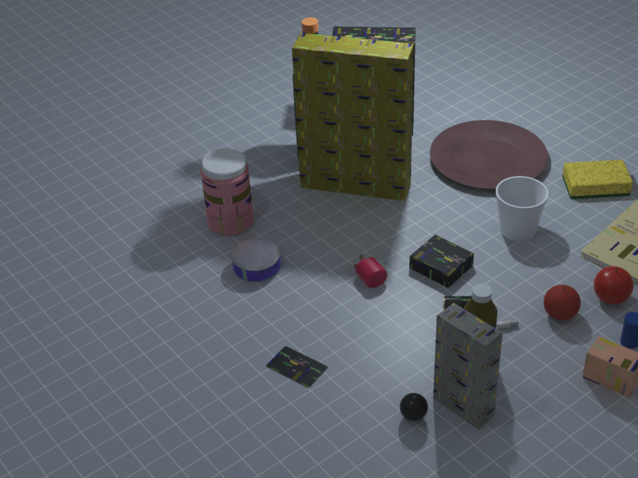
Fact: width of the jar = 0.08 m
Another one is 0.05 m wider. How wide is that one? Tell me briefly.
Going by the figure you gave, it's 0.13 m.
